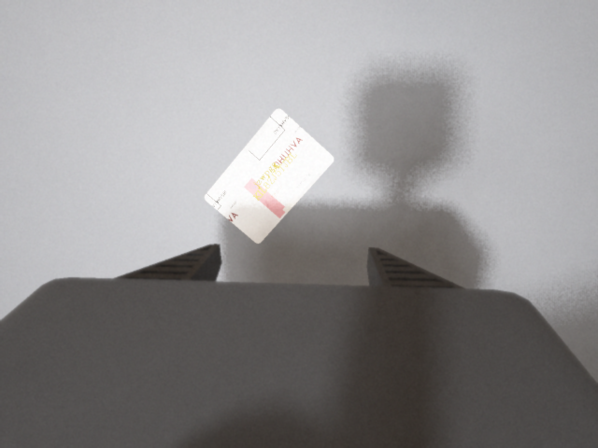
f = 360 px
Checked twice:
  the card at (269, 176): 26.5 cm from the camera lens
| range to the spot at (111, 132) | 26.5 cm |
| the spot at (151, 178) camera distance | 27.1 cm |
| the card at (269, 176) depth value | 26.5 cm |
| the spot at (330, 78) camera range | 24.9 cm |
